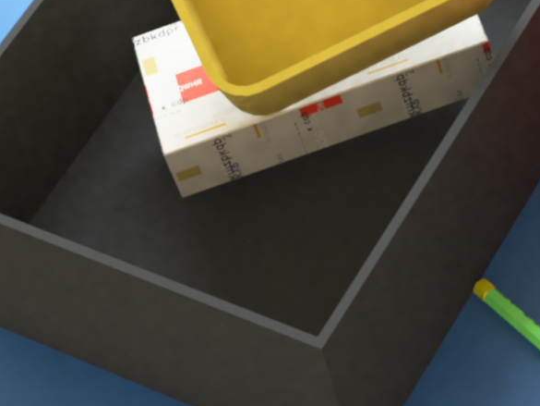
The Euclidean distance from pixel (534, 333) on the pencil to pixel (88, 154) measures 0.3m.
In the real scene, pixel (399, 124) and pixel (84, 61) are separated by 0.18m, point to point.
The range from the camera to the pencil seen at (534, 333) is 1.29m.
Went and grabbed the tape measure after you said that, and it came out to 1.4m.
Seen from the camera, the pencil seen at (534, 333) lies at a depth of 1.4m.
